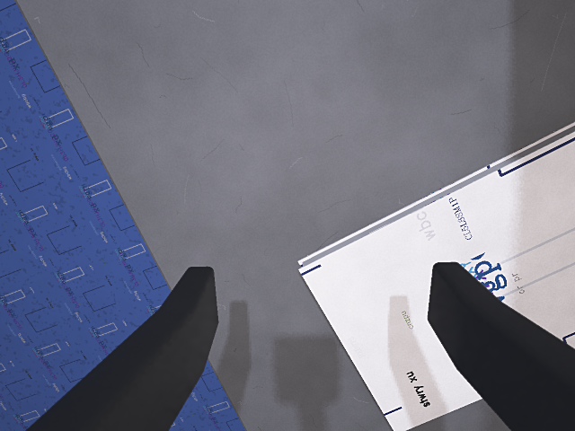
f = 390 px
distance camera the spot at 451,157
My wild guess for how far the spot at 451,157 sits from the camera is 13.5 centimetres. About 19.9 centimetres
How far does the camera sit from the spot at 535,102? About 19.2 centimetres
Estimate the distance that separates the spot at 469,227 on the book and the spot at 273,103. About 11.8 centimetres
